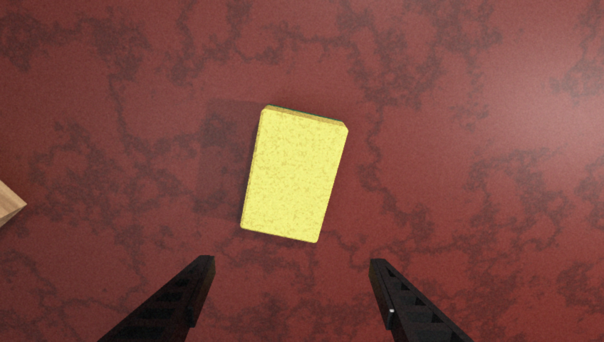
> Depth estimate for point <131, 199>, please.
25.1cm.
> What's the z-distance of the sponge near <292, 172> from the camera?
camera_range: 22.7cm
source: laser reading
22.7cm.
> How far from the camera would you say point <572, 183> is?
26.2cm.
